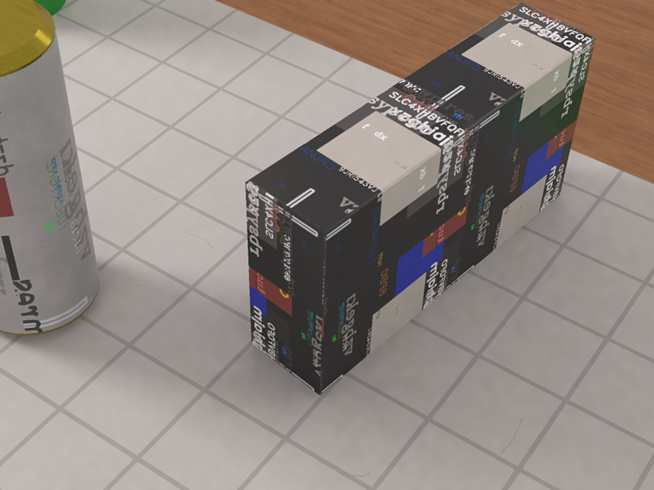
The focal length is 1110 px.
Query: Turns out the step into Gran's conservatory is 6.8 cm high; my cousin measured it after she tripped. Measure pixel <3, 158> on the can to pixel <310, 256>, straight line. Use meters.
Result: Around 0.111 meters.
